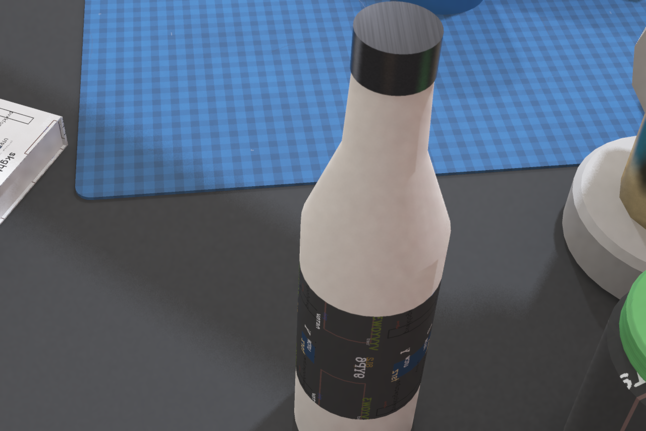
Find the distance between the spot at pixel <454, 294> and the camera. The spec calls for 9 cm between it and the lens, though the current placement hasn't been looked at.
around 53.7 cm
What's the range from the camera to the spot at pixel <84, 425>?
around 47 cm
